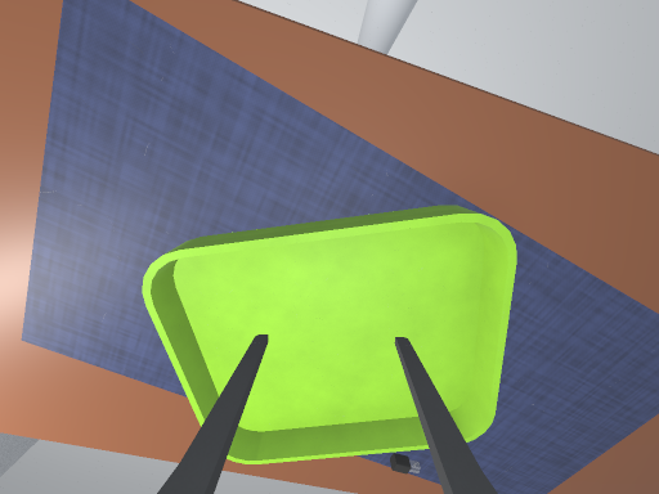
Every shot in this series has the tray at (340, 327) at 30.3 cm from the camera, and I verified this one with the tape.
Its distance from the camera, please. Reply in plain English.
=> 30.3 cm, as you mentioned.
